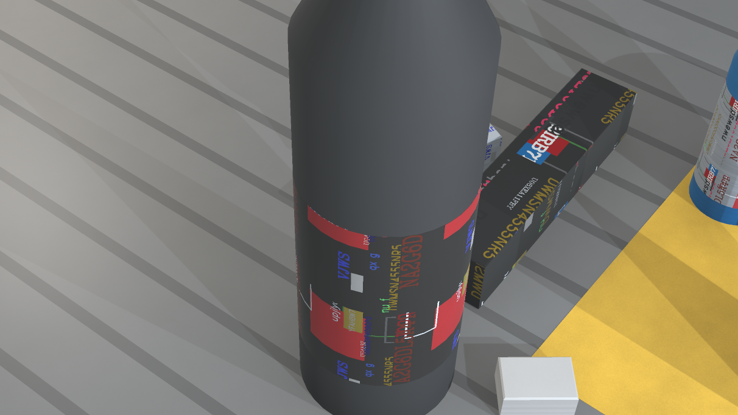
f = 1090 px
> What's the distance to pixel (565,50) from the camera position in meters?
0.815 m.
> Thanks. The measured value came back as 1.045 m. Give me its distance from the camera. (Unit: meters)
1.045 m.
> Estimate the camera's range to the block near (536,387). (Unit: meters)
0.75 m.
